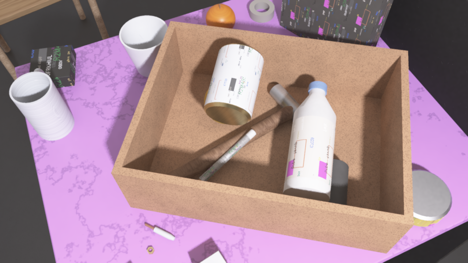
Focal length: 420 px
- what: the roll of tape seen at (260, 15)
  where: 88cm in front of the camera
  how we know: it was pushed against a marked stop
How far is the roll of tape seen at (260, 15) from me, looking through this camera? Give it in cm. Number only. 88
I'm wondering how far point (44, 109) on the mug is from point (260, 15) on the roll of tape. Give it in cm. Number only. 45.9
